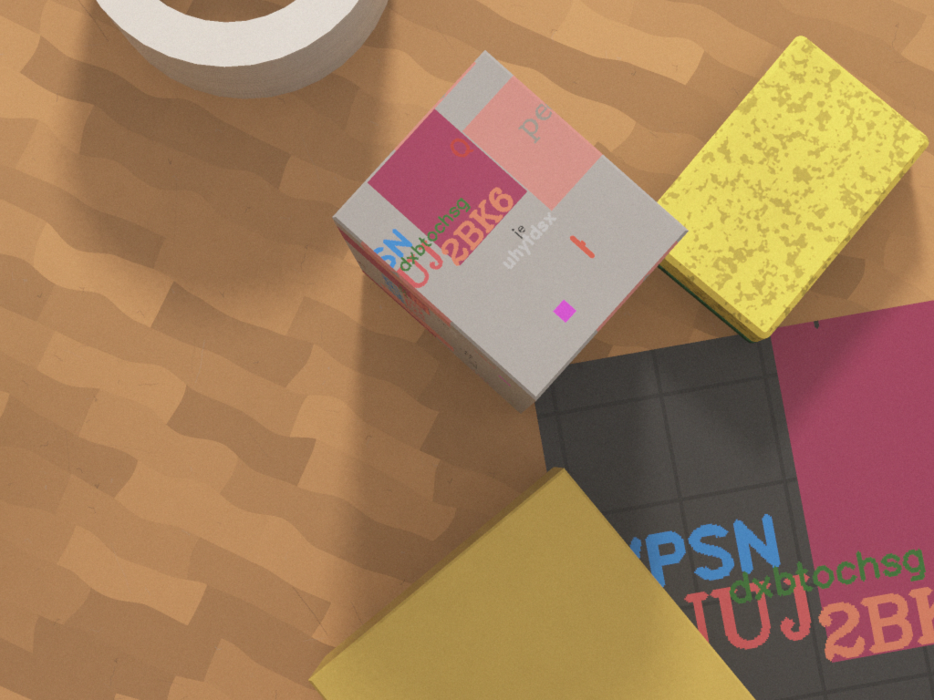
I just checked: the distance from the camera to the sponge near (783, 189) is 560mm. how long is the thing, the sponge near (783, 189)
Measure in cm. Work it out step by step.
Depth ≈ 56.0 cm (your figure)
Edge pixels: (691, 295), (865, 86)
Span in pixels = √((865 − 691)² + (295 − 86)²) = 272 px
Focal length ≈ 1660 px
Physical span = depth × span in pixels / focal length = 56.0 × 272 / 1660 = 9.2 cm
